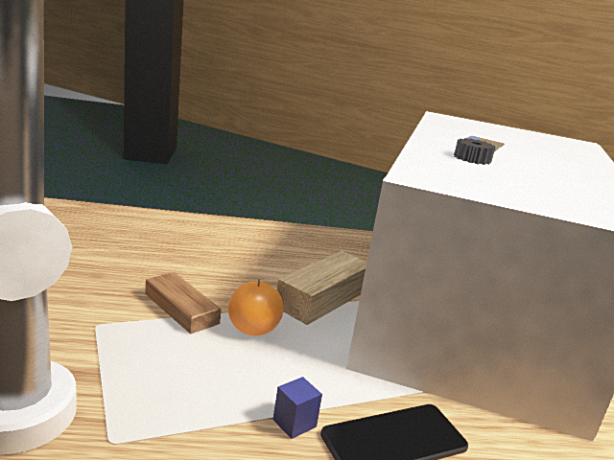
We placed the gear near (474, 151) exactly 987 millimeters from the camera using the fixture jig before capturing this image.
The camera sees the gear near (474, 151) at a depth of 987 millimeters.
